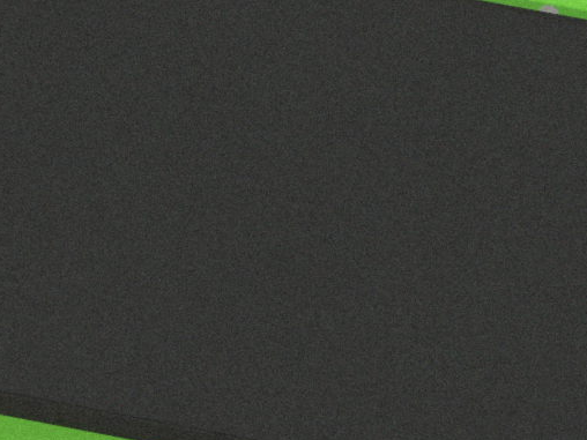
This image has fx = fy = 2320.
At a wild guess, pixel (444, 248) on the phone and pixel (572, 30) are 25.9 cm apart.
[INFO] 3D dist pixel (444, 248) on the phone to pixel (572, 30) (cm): 3.6
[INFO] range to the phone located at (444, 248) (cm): 31.3
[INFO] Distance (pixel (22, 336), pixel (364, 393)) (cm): 4.6
